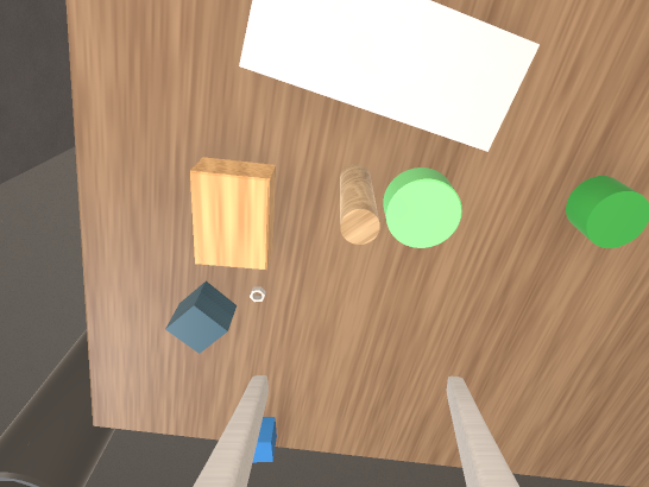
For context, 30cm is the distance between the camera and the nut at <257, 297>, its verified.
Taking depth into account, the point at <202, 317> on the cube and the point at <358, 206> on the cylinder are 14cm apart.
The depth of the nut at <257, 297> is 30cm.
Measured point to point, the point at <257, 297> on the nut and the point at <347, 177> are 11cm apart.
